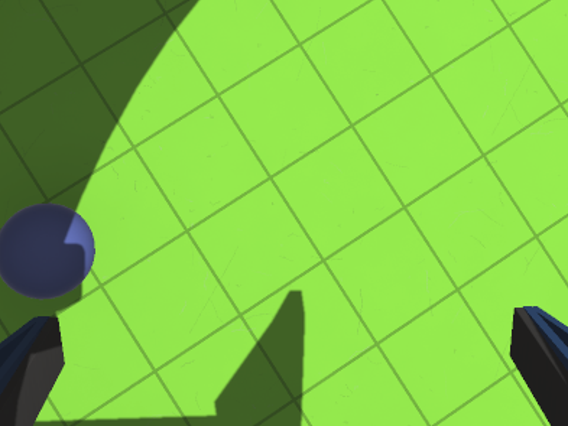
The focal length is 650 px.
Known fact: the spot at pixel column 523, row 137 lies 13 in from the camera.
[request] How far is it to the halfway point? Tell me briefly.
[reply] That comes to 6.5 in.
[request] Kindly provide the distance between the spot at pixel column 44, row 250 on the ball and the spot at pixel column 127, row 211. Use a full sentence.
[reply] Between the spot at pixel column 44, row 250 on the ball and the spot at pixel column 127, row 211, the distance is 2.1 in.
